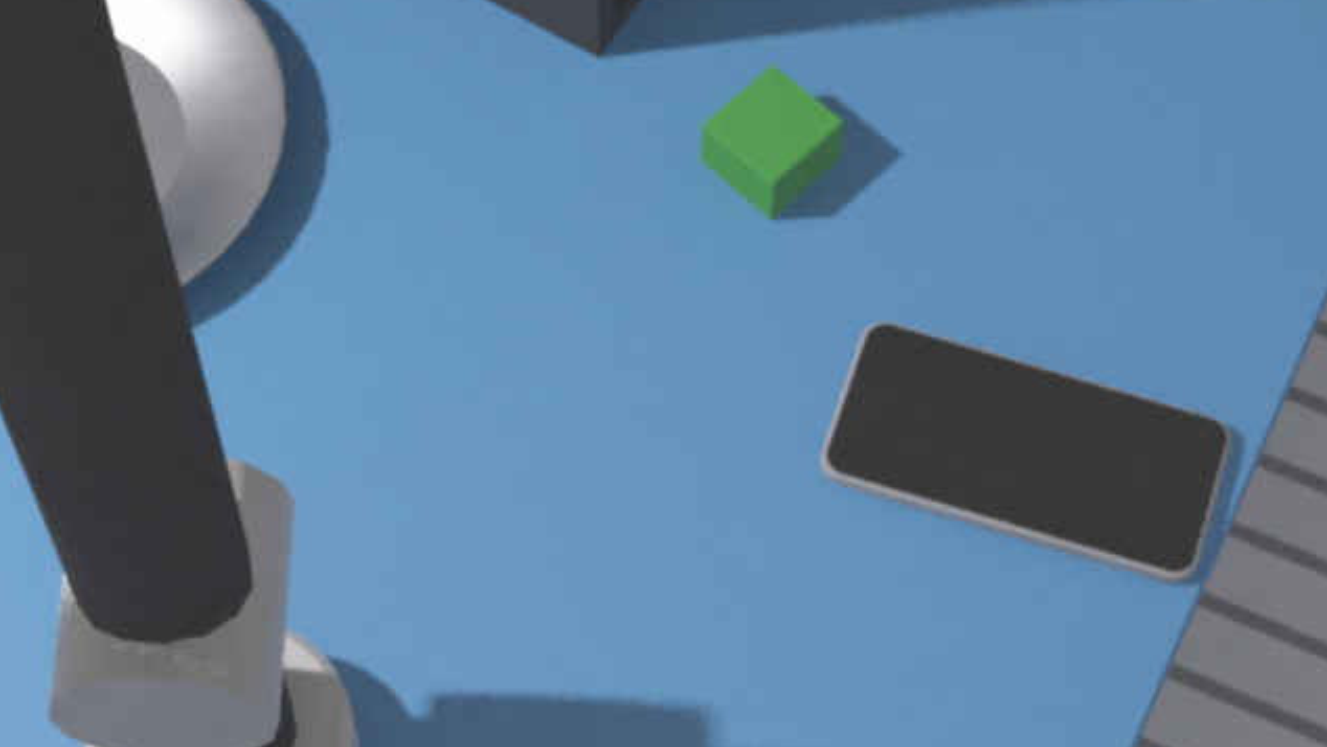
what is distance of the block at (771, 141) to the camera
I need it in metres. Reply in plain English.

The camera is 1.23 m from the block at (771, 141).

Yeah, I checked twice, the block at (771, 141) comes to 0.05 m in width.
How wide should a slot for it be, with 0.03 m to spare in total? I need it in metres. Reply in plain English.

That would be 0.08 m.

